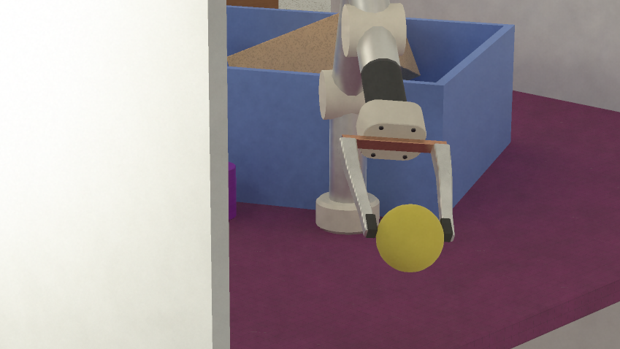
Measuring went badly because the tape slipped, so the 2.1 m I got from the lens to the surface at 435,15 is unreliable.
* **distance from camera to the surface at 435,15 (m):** 2.83
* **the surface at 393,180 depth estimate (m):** 2.08
